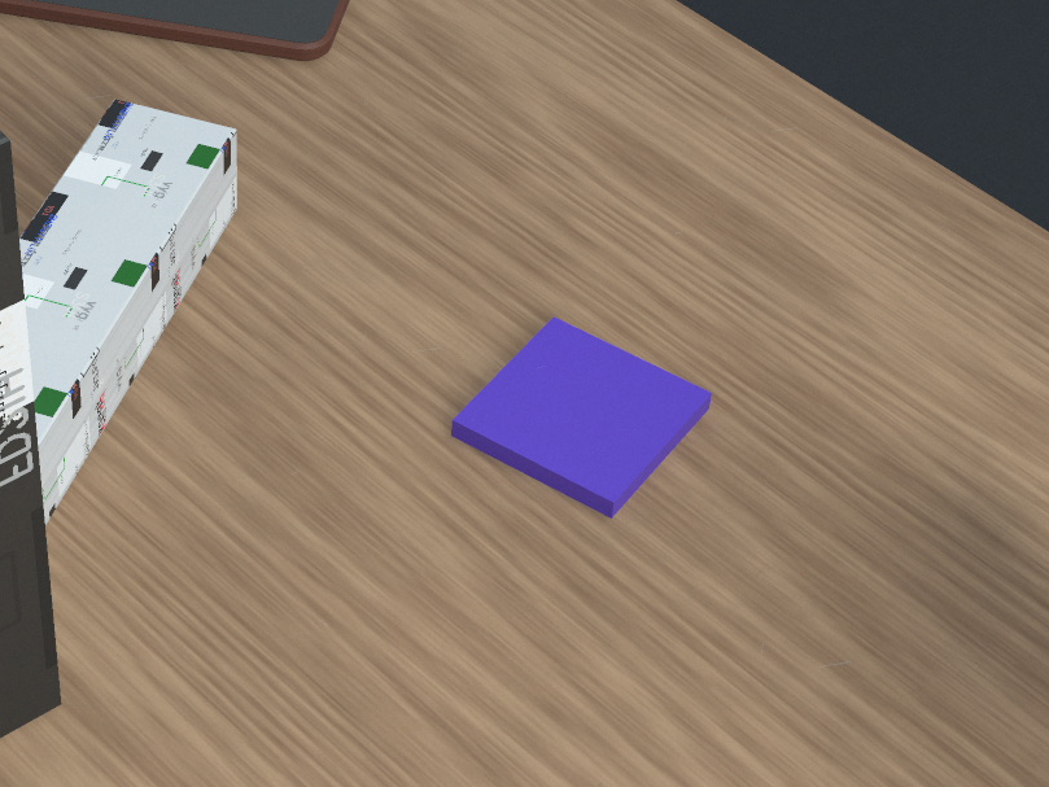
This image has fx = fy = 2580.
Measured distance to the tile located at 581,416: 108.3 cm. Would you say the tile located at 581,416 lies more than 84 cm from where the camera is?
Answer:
Yep
